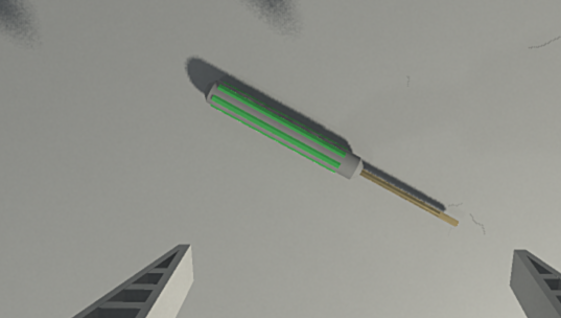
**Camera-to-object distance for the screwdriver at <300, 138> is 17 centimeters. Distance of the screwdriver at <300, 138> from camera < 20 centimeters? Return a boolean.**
True

